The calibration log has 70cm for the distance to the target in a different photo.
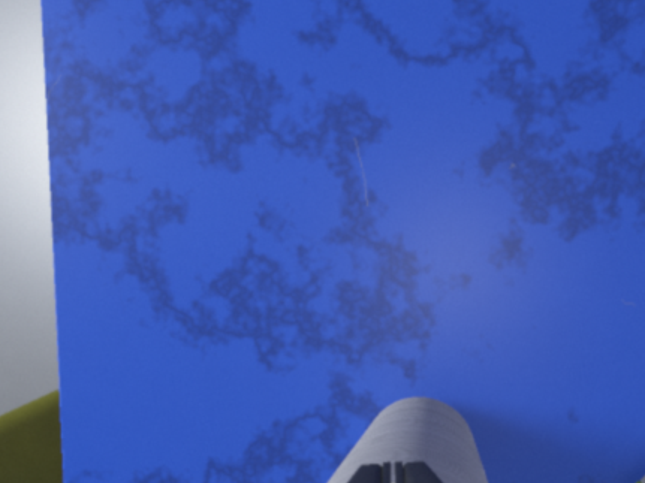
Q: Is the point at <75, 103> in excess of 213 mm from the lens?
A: yes
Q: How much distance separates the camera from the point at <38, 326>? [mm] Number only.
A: 1253
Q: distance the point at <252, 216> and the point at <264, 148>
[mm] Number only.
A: 33
